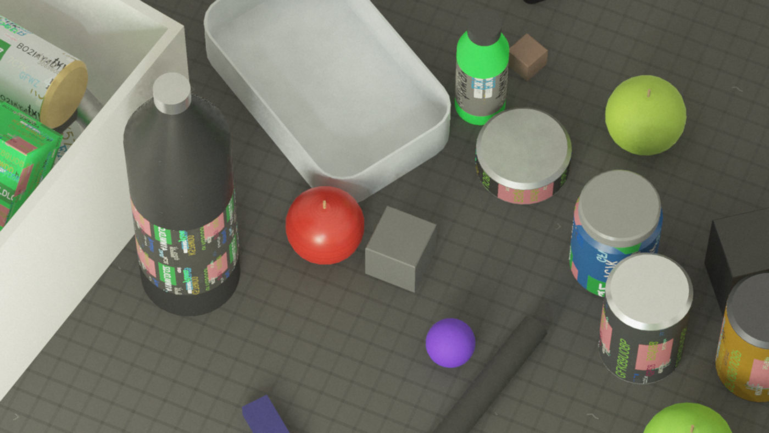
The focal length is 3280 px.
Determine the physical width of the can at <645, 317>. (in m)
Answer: approx. 0.07 metres
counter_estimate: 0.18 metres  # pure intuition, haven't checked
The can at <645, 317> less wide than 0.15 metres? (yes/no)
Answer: yes
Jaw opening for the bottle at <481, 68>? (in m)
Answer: approx. 0.05 metres
